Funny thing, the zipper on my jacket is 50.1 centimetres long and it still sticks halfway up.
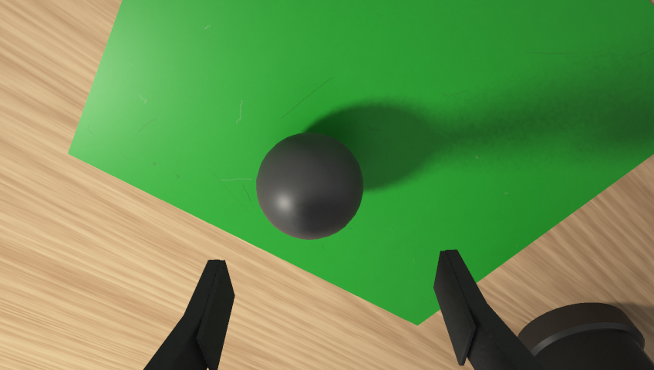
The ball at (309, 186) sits 16 centimetres from the camera.
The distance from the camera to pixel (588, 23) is 17 centimetres.
